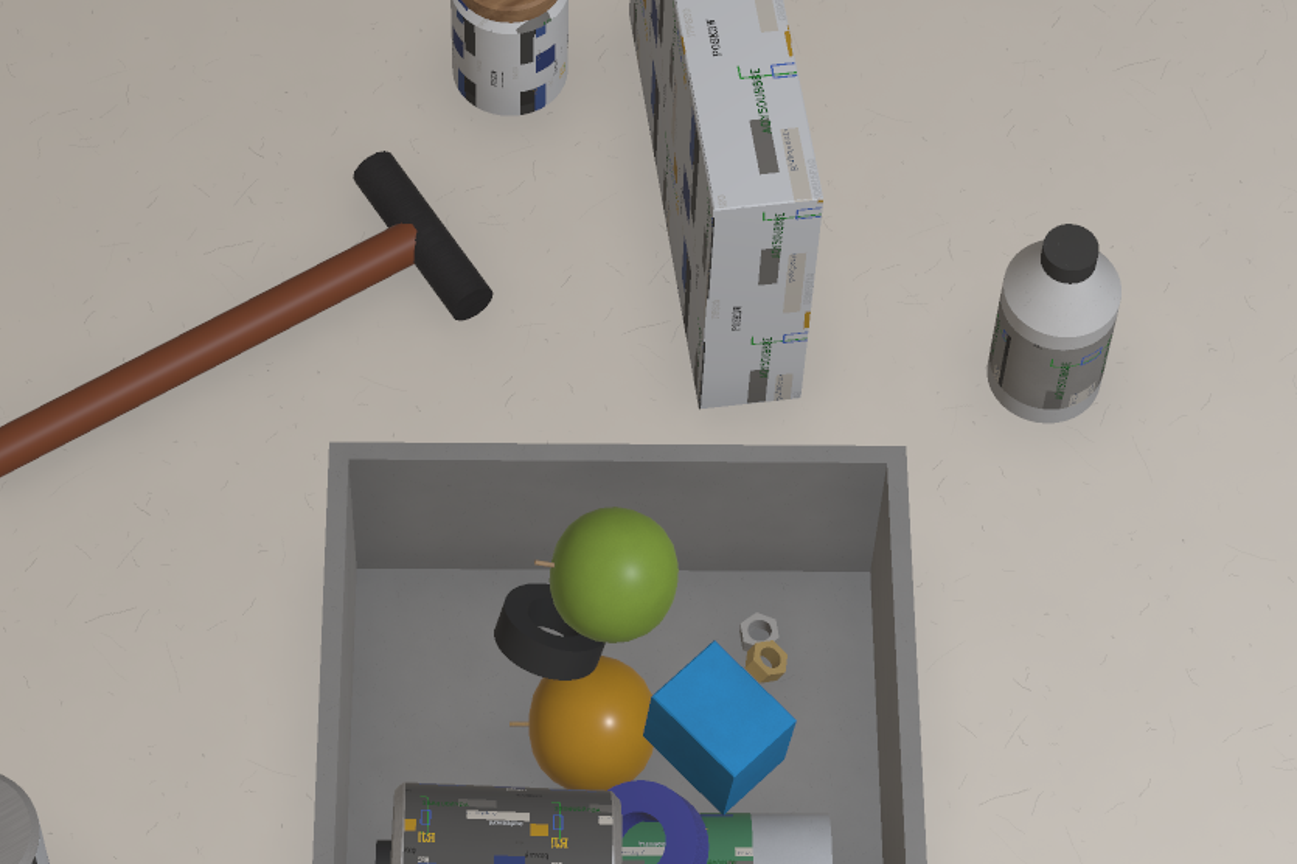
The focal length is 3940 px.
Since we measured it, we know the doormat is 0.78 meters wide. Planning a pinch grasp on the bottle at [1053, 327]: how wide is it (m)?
Edge to edge, the bottle at [1053, 327] spans 0.06 meters.

